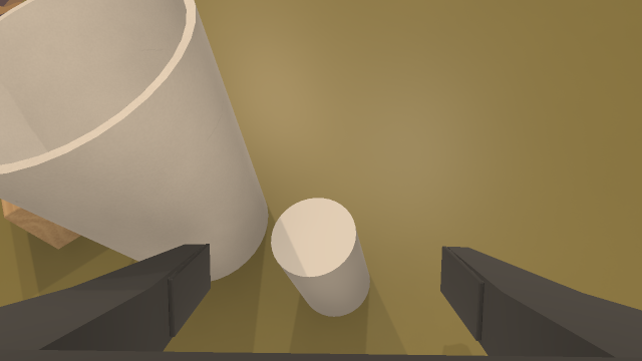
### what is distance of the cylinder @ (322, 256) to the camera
145mm

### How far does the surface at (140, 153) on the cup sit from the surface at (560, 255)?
166mm

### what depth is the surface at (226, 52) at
298mm

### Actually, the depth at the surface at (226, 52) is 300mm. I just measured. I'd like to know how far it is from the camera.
300mm

